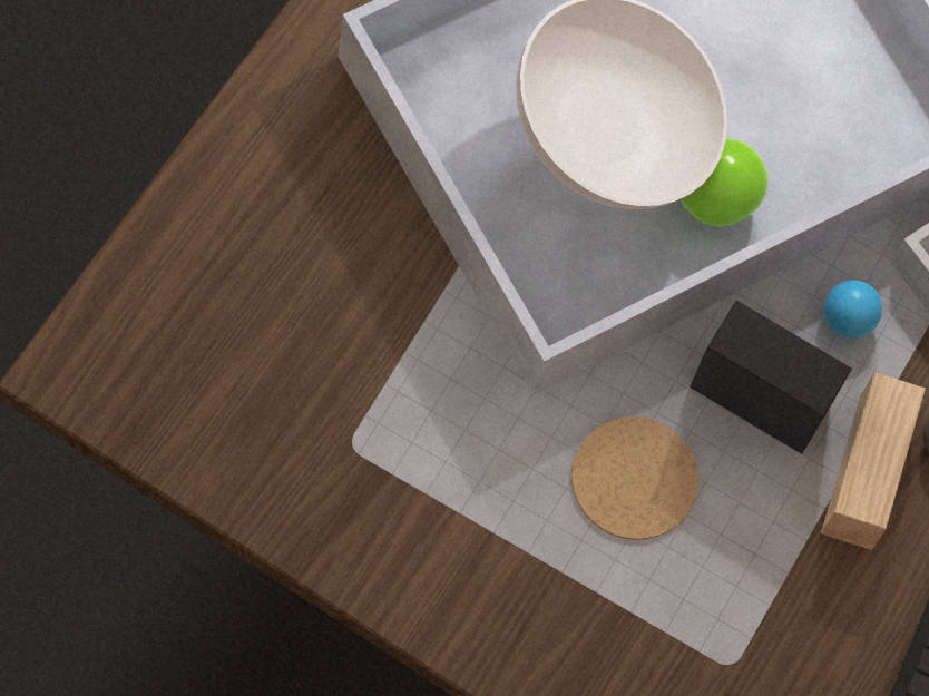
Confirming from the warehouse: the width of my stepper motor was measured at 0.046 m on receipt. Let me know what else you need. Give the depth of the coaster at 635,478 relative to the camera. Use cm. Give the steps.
Actual size ~ 9.1 cm
Edges: (571, 478), (697, 478)
Size in pixels = 697 - 571 = 126 px
Focal length ~ 3580 px
Distance = focal length * actual size / size in pixels = 3580 * 9.1 / 126 = 258.6 cm
